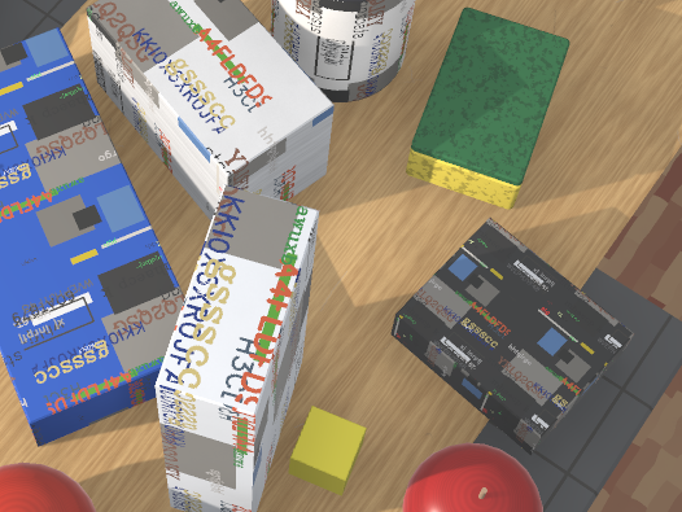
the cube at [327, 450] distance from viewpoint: 75.3 centimeters
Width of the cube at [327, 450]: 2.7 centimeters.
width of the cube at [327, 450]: 2.7 centimeters
